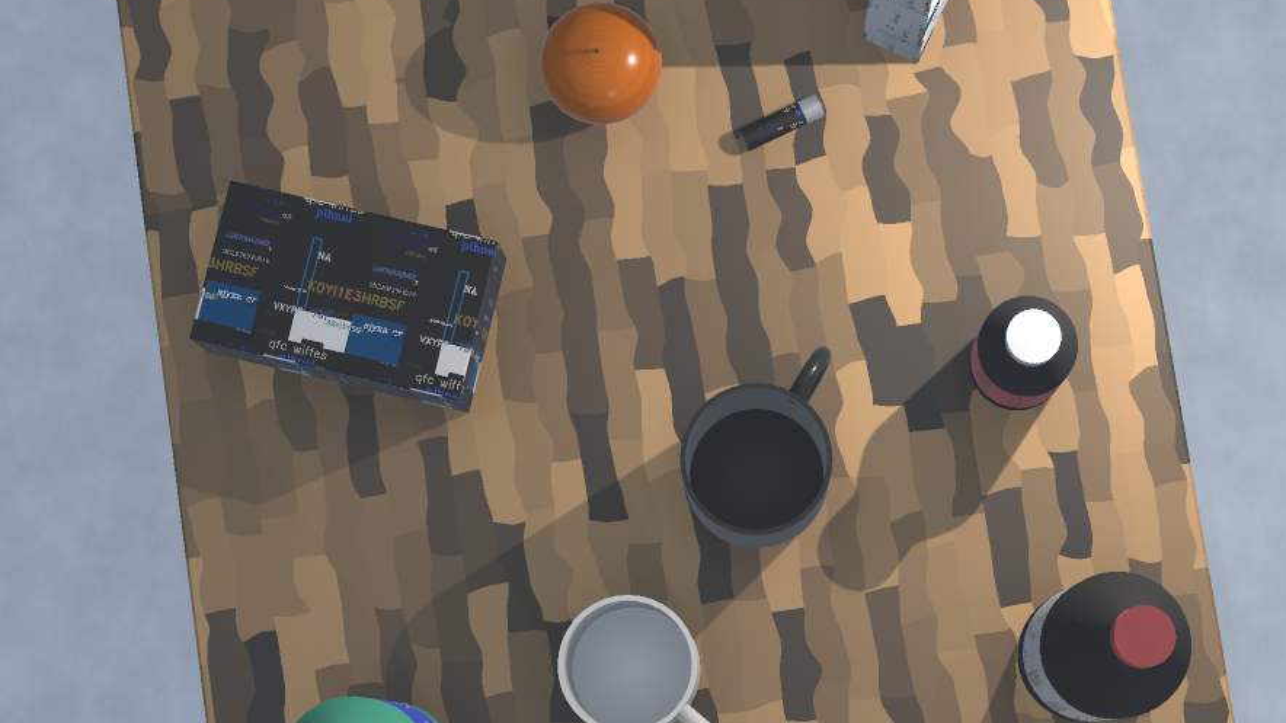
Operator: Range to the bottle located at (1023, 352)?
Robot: 5.7 ft
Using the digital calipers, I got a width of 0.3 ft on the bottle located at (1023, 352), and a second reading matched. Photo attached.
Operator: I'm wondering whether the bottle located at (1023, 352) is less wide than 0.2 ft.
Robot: no
